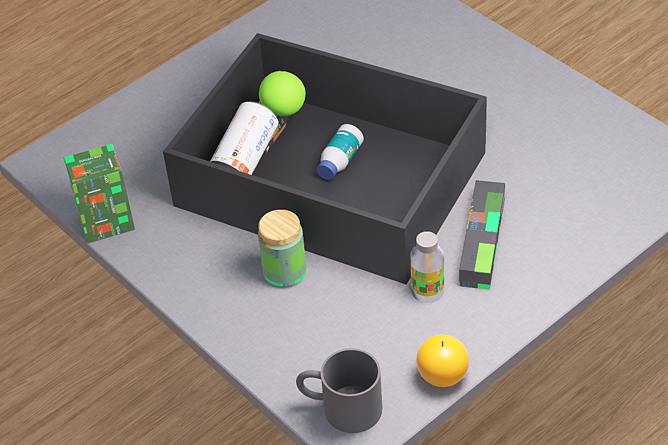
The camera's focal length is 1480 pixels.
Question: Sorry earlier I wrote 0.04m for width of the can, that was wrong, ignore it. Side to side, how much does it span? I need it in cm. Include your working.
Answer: Depth ≈ 225.8 cm
Edge pixels: (227, 128), (265, 148)
Apparent span = sqrt((265 - 227)^2 + (148 - 128)^2) = 43 px
Real span = depth * apparent span / focal length = 225.8 * 43 / 1480 = 6.6 cm
